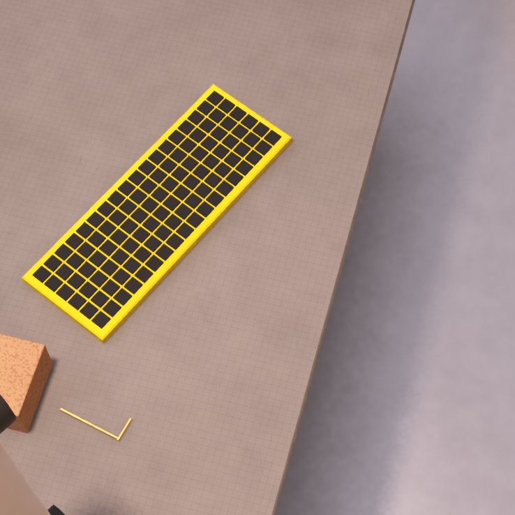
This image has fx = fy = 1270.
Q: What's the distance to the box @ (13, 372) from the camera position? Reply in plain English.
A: Along the camera's viewing axis, the box @ (13, 372) is 1.41 metres out.
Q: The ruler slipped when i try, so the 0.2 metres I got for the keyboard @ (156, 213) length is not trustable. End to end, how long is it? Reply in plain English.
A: The true length of the keyboard @ (156, 213), not its pixel size, is 0.36 metres.
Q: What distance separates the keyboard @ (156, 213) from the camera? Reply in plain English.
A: In camera coordinates, the keyboard @ (156, 213) has a depth of 1.56 metres.
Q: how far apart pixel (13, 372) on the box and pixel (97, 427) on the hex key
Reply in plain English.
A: Straight-line distance, pixel (13, 372) on the box to pixel (97, 427) on the hex key: 0.11 metres.
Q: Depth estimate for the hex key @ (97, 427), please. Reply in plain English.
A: Measured from the camera, the hex key @ (97, 427) is 1.44 metres away.
